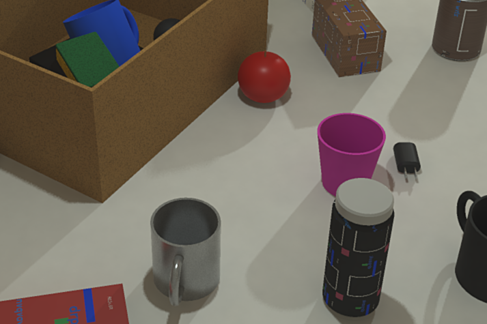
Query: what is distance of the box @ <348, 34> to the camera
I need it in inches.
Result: 48.9
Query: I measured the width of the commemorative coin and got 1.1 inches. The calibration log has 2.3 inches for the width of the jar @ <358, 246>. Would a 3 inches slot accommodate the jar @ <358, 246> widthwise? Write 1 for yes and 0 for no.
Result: 1
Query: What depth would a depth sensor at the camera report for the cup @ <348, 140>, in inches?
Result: 42.4
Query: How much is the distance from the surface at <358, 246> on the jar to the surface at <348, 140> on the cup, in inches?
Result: 10.1
